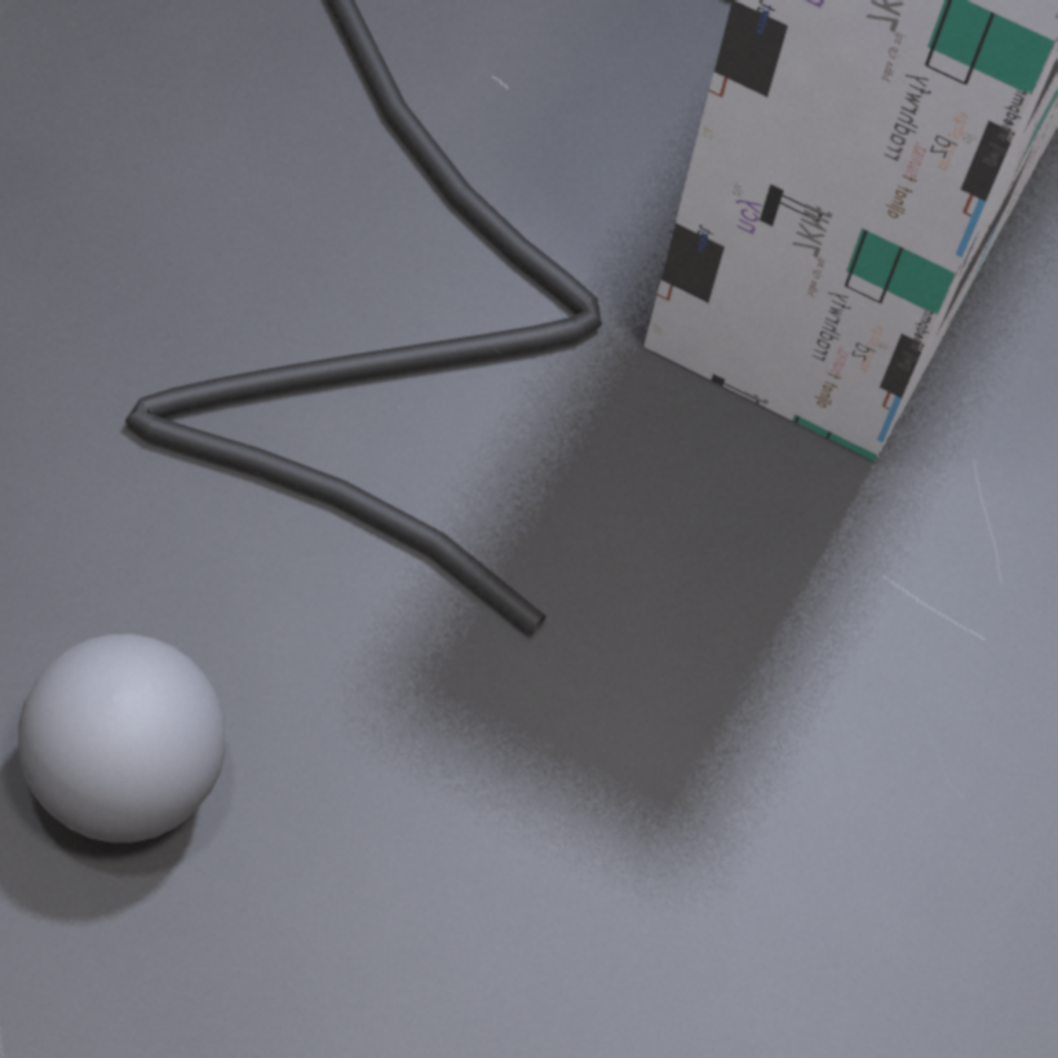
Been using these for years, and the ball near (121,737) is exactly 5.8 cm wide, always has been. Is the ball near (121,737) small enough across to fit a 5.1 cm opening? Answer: No.
